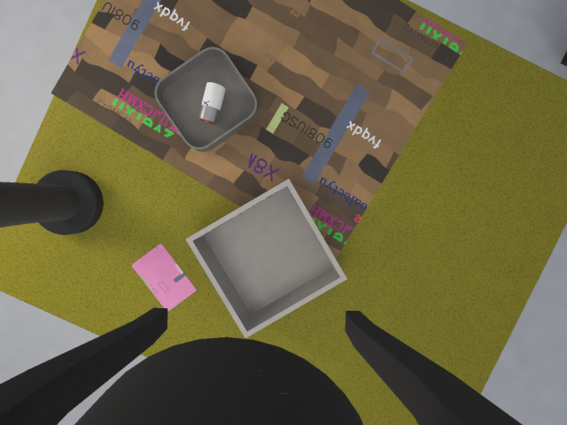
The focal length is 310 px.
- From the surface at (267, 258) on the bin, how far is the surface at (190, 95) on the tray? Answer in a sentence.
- From the surface at (267, 258) on the bin to the surface at (190, 95) on the tray it is 258mm.
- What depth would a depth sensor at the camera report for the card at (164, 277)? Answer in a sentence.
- Along the camera's viewing axis, the card at (164, 277) is 456mm out.
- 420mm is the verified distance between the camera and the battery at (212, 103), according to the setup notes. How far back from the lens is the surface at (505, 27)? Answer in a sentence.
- The surface at (505, 27) sits 1120mm from the camera.
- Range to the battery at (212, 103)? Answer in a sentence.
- The z-distance from the camera to the battery at (212, 103) is 420mm.
